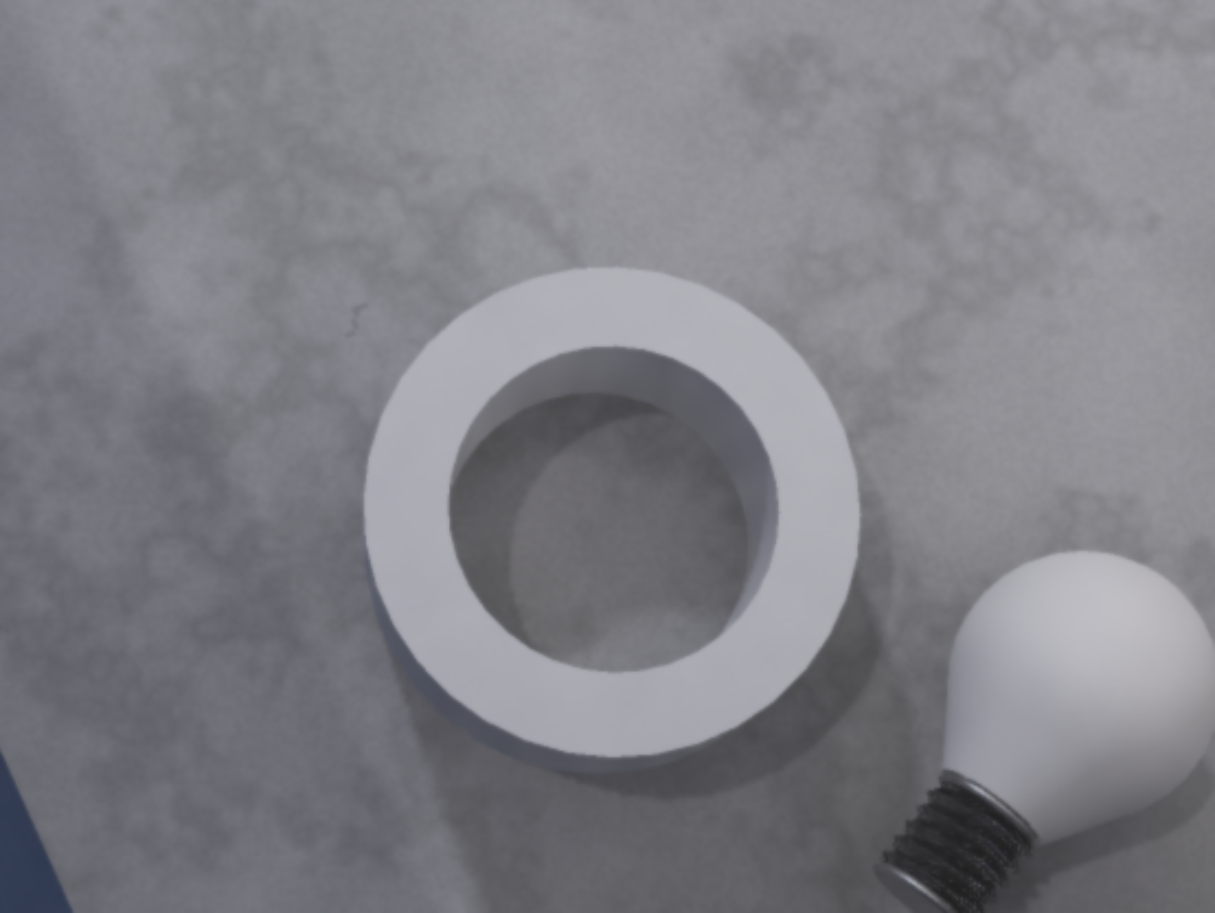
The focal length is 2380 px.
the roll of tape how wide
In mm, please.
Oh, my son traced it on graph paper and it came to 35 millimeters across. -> 35 millimeters
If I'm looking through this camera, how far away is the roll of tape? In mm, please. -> 175 millimeters
